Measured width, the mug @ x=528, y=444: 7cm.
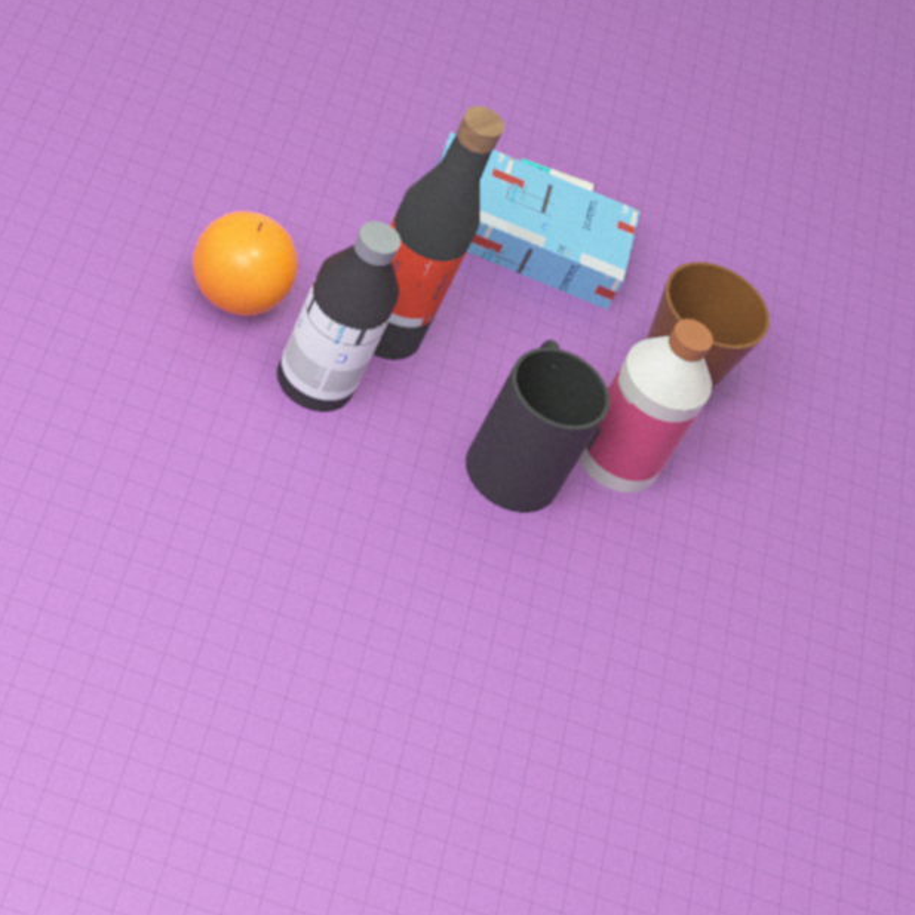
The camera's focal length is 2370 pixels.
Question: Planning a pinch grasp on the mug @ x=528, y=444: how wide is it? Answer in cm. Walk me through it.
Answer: True size = 7.0 cm (your figure)
Answer: 7.0 cm
